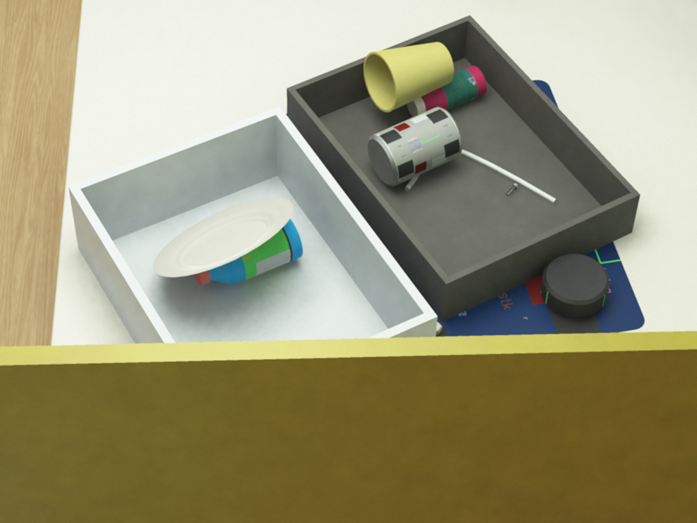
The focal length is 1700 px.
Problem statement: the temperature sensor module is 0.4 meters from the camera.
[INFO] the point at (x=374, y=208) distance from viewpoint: 2.2 meters
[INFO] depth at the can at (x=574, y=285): 2.1 meters
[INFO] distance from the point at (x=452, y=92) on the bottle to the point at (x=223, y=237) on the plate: 0.4 meters
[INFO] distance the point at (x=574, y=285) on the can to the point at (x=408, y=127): 0.3 meters
